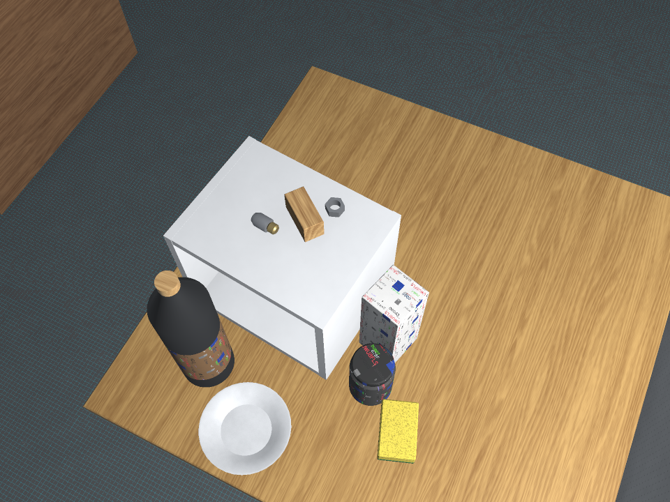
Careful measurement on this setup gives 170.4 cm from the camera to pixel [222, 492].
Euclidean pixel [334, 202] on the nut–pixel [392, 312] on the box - 19.4 cm
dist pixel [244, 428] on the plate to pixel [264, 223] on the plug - 35.4 cm
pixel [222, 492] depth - 170.4 cm
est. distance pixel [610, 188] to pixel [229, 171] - 75.9 cm
